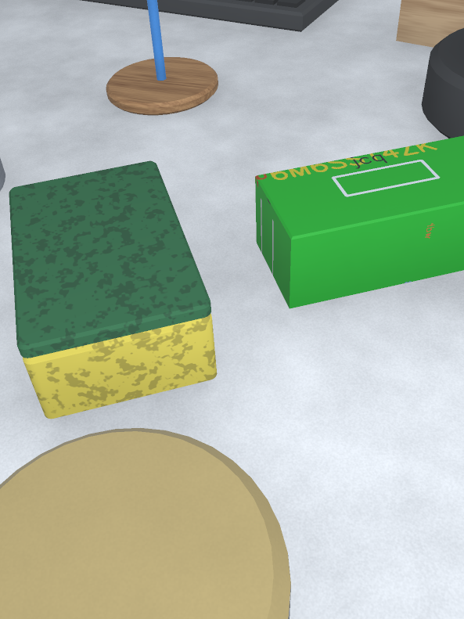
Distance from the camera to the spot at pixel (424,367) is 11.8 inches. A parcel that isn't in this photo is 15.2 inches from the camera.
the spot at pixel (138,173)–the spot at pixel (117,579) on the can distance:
8.5 inches
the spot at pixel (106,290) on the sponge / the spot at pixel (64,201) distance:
3 inches
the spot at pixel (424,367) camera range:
11.8 inches
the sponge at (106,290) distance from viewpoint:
10.8 inches
